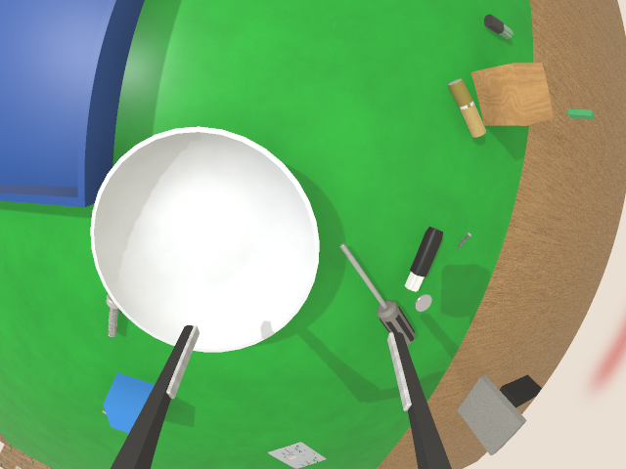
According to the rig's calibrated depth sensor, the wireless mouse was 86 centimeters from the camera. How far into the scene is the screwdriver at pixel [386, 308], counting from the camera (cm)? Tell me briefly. Roughly 21.7 centimeters.
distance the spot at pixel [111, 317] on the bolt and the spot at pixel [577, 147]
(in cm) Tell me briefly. About 266.1 centimeters apart.
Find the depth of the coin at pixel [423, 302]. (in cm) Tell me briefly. 23.9 centimeters, roughly.
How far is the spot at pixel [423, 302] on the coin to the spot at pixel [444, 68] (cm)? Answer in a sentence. They're about 21.2 centimeters apart.
